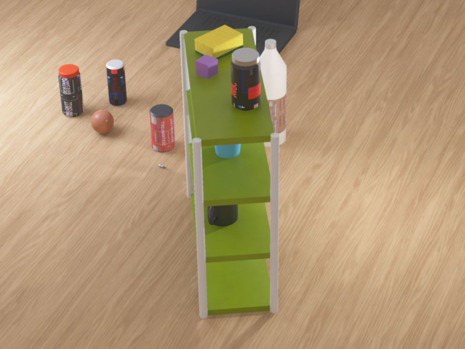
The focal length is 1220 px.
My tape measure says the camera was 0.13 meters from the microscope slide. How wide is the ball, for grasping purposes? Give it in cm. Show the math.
Depth ≈ 344.4 cm
Edges: (94, 113), (110, 129)
Span in pixels = √((110 - 94)² + (129 - 113)²) = 23 px
True span = depth × span in pixels / focal length = 344.4 × 23 / 1220 = 6.5 cm
